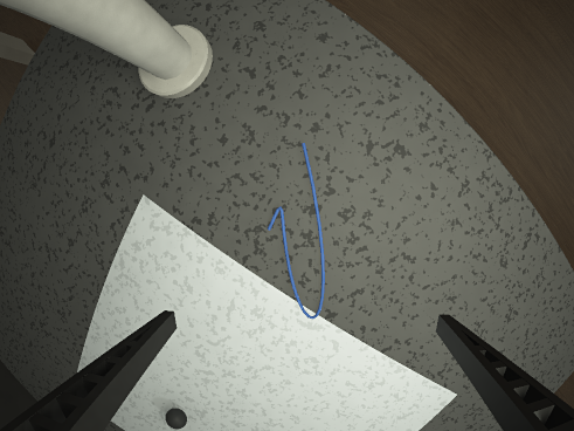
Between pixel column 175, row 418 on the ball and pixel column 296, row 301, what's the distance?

My estimate is 26.9 centimeters.

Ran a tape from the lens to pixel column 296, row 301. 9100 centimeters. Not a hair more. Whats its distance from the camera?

It looks closer to 35.3 centimeters, so I'd double-check that 9100 centimeters.

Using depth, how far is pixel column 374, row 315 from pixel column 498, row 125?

They're about 108.2 centimeters apart.

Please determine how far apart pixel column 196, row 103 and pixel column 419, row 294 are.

It's about 35 centimeters.

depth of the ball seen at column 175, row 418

Roughly 36.6 centimeters from the viewpoint.

